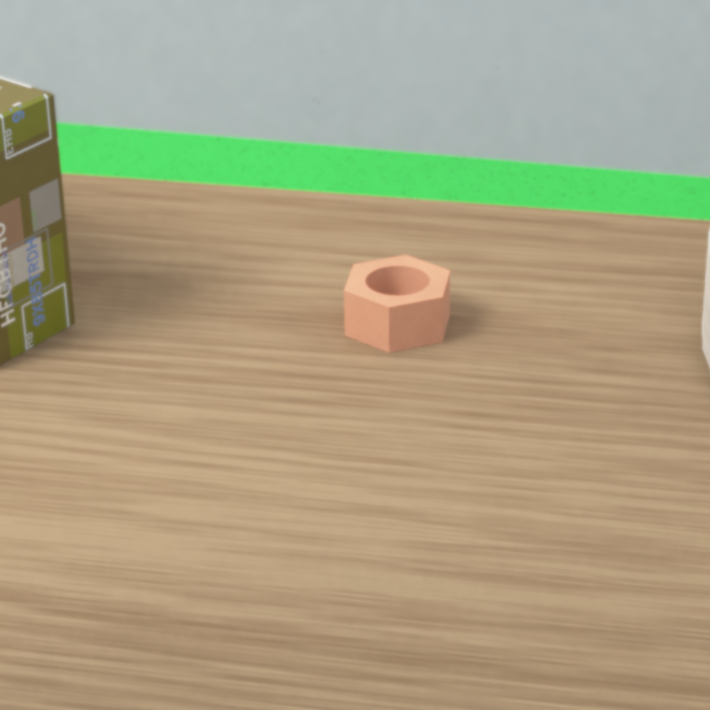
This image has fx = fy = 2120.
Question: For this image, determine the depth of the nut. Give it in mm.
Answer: 540 mm

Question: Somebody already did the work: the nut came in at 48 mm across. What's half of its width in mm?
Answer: 24 mm

